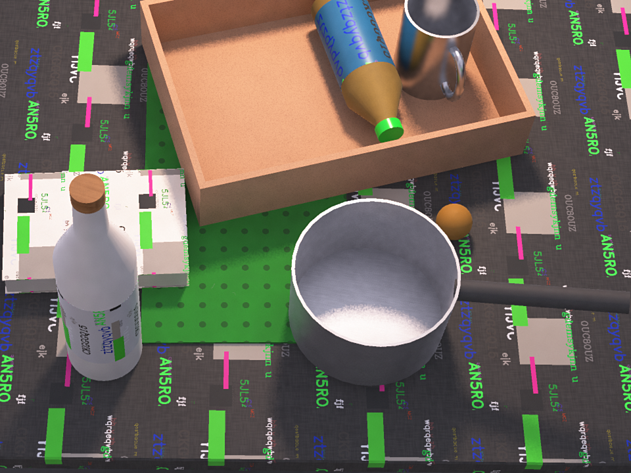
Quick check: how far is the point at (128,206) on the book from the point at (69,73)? 0.22 m.
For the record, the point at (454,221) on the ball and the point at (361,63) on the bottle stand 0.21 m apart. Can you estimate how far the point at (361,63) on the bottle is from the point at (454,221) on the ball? 0.21 m.
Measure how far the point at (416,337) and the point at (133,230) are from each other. 0.33 m.
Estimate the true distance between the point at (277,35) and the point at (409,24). 0.19 m.
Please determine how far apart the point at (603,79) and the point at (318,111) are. 0.35 m.
